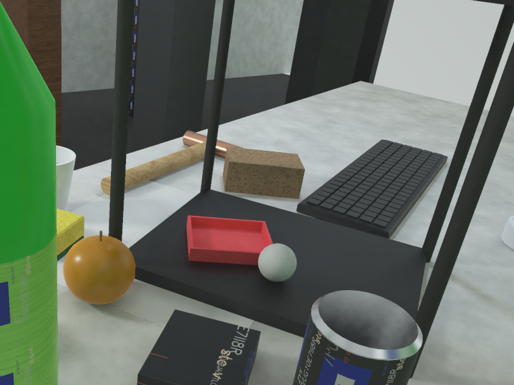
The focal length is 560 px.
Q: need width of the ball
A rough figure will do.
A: 4 cm
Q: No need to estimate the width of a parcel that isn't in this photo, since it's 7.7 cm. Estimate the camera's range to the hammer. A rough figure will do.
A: 84 cm
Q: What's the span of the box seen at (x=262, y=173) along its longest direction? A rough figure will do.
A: 12 cm
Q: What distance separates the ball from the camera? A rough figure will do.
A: 56 cm
